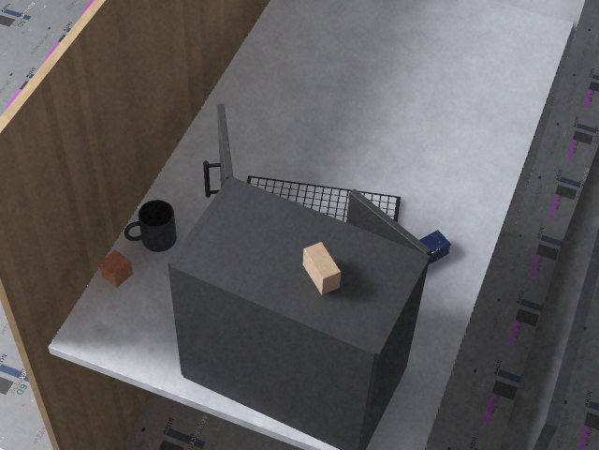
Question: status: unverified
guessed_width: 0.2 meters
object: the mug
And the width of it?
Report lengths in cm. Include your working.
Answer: Distance from the camera ≈ 228.7 cm
Edges: (139, 217), (176, 234)
Size in pixels = √((176 − 139)² + (234 − 217)²) = 41 px
Focal length ≈ 1040 px
True size = distance from the camera × size in pixels ÷ focal length = 228.7 × 41 ÷ 1040 = 9.0 cm
